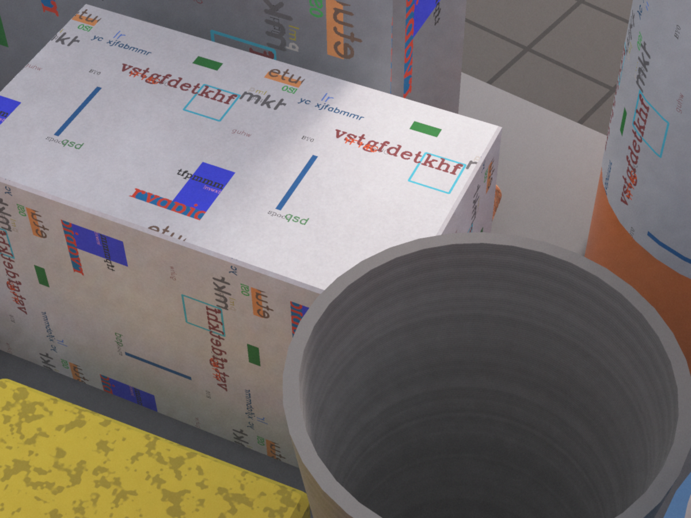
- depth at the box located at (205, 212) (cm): 30.3
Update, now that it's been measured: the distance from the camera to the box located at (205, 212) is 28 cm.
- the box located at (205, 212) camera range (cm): 28
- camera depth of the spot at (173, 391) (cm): 32
